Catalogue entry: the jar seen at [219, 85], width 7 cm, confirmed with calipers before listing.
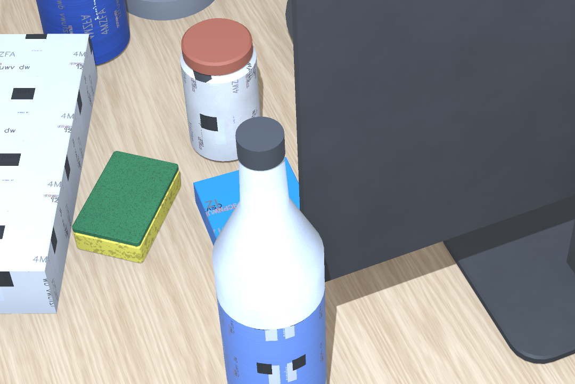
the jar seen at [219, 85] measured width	7 cm.
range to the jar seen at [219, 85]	121 cm.
